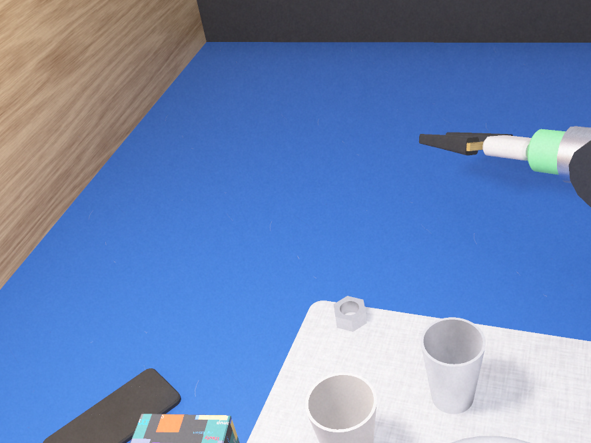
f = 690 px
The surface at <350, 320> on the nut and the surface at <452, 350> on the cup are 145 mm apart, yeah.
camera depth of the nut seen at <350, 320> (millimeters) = 844
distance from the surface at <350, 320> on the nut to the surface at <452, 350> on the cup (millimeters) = 145
